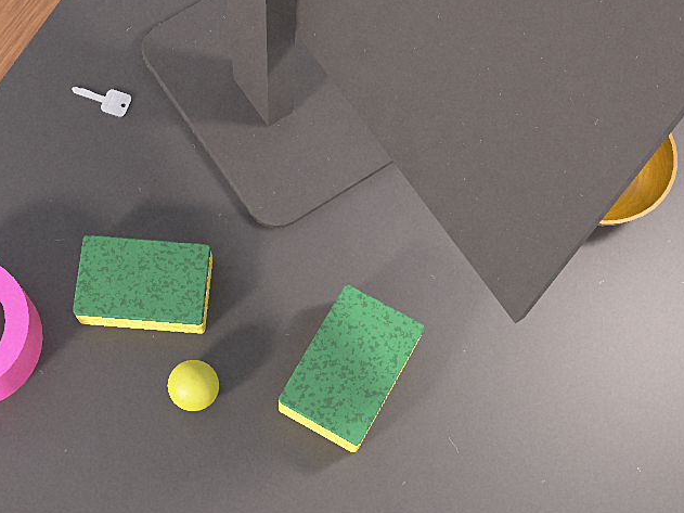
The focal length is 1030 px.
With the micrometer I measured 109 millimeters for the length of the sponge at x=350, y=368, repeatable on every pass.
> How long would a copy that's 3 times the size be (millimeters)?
327 millimeters
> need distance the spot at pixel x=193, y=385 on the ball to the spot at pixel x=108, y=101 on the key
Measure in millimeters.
270 millimeters
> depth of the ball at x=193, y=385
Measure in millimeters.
766 millimeters
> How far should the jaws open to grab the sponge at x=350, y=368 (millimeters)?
69 millimeters
